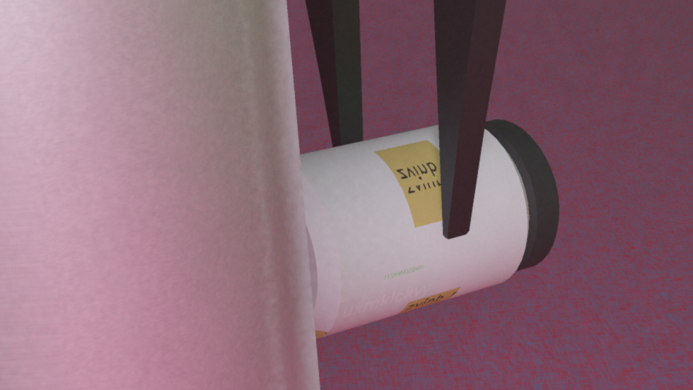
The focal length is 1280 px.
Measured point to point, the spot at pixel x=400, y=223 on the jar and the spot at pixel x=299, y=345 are 312 mm apart.
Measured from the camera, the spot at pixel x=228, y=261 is 127 mm away.
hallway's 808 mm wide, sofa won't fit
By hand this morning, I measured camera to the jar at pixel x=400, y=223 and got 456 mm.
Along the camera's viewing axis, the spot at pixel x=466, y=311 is 1220 mm out.
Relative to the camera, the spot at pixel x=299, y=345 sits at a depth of 145 mm.
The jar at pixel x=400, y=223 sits 456 mm from the camera.
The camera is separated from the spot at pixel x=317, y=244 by 444 mm.
